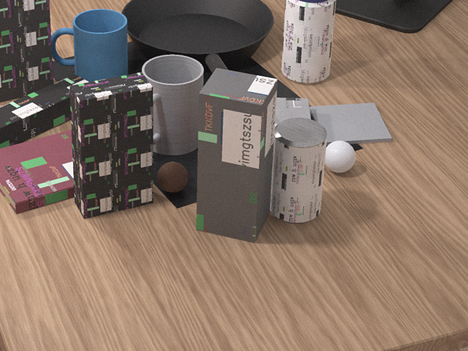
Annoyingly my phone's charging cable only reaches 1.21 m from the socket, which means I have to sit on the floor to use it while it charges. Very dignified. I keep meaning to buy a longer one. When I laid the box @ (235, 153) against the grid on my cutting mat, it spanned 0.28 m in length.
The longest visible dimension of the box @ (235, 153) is 0.28 m.
